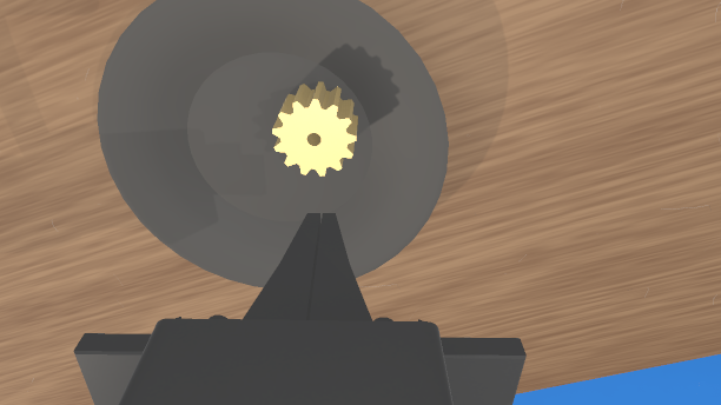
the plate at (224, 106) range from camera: 9 inches
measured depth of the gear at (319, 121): 9 inches
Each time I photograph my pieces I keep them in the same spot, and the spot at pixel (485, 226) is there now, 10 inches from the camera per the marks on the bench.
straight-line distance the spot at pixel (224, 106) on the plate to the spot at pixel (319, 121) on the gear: 2 inches
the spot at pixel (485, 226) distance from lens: 10 inches
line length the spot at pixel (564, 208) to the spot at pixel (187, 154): 7 inches
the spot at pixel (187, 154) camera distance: 9 inches
